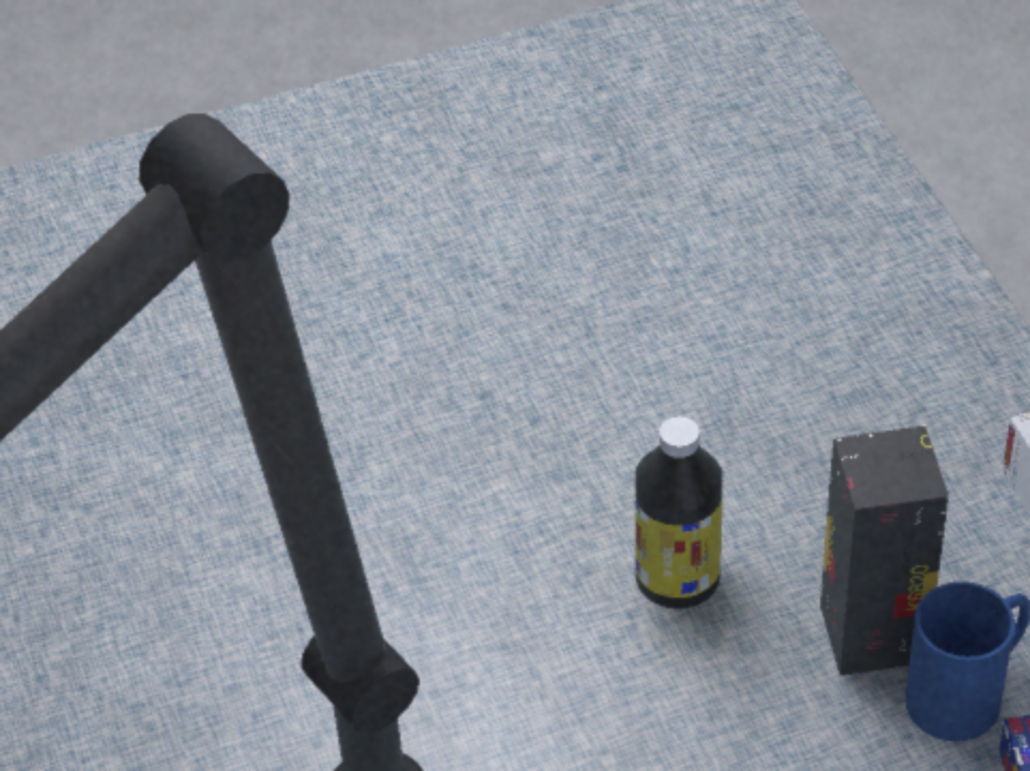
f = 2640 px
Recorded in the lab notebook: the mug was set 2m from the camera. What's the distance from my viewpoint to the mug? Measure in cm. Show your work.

Distance from the camera ≈ 200.0 cm (as stated)
Answer: 200.0 cm
